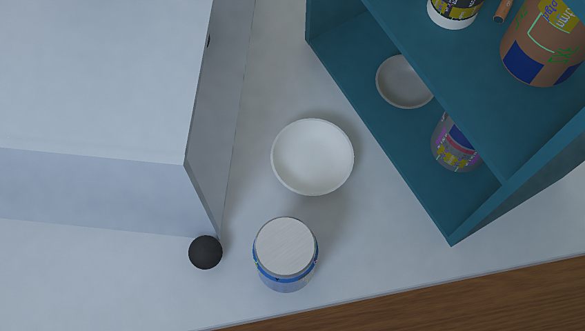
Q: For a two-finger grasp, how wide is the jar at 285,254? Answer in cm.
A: about 6.6 cm
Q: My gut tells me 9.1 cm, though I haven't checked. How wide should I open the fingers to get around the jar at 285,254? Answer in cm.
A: about 6.6 cm
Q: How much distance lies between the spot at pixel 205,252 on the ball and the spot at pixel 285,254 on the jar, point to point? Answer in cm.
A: about 10.8 cm
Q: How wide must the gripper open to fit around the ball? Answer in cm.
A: about 3.8 cm
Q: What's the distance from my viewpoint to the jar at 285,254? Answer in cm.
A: about 60 cm
